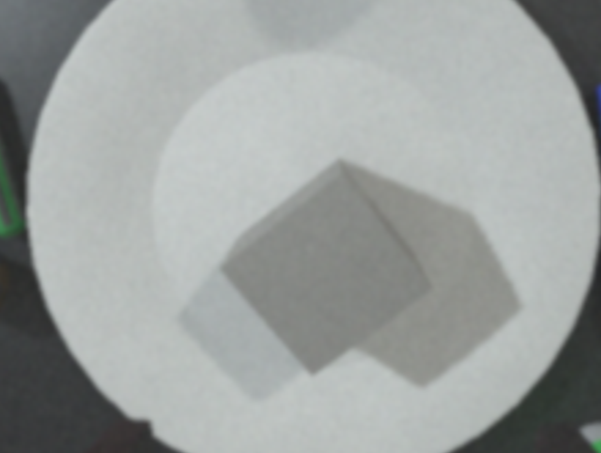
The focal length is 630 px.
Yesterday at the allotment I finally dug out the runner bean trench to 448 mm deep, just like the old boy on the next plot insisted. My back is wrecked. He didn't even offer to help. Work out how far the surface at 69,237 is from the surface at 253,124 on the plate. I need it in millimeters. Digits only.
95
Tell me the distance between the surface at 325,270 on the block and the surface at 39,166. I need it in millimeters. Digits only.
130
